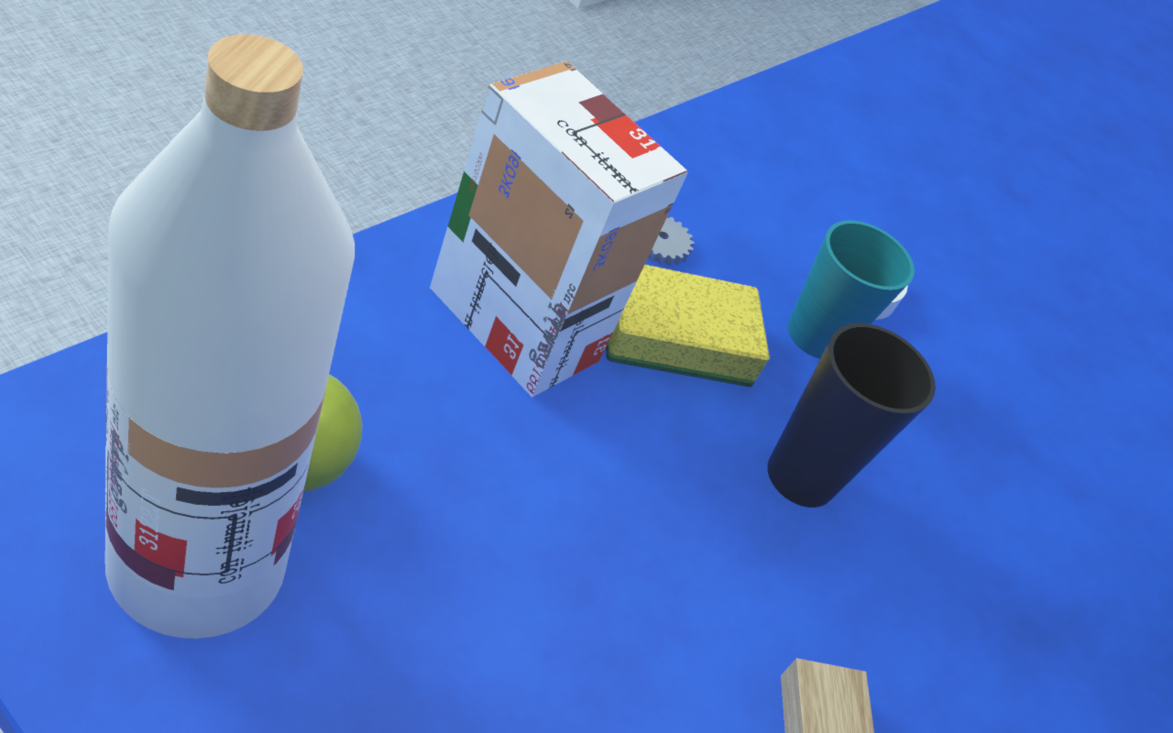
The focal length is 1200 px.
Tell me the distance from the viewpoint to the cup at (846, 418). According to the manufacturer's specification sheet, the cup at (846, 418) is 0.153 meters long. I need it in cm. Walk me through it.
Real size = 15.3 cm (your figure)
Edges: (769, 477), (908, 342)
Size in pixels = √((908 − 769)² + (477 − 342)²) = 194 px
Depth = focal length × real size / size in pixels = 1200 × 15.3 / 194 = 94.6 cm
